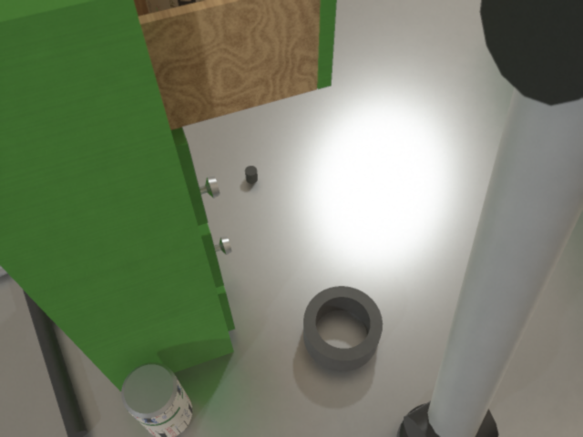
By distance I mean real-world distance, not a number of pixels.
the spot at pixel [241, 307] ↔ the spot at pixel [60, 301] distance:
346 millimetres
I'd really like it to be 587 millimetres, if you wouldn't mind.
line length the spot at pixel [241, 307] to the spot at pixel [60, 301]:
346 millimetres
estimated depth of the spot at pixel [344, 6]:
1228 millimetres
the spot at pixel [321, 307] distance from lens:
814 millimetres
